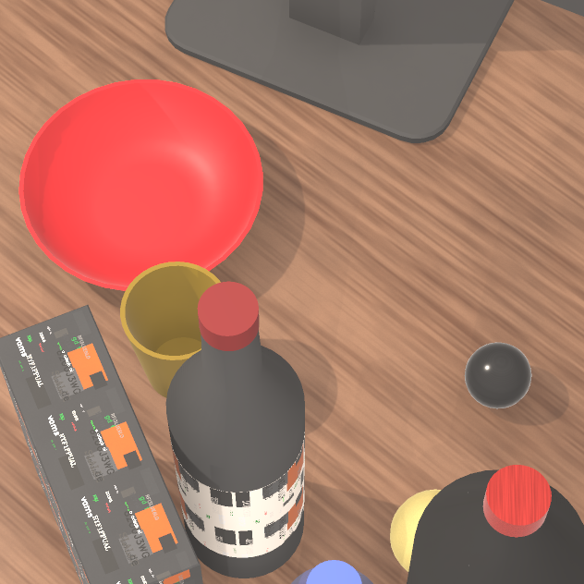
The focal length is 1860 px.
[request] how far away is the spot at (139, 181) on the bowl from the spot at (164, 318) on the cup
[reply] 0.124 metres
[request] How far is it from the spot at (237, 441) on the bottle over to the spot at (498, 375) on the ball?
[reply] 0.255 metres
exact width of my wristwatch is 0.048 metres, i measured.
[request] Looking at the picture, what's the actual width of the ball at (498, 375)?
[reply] 0.042 metres
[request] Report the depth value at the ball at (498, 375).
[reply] 1.178 metres
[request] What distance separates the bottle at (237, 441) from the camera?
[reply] 0.986 metres
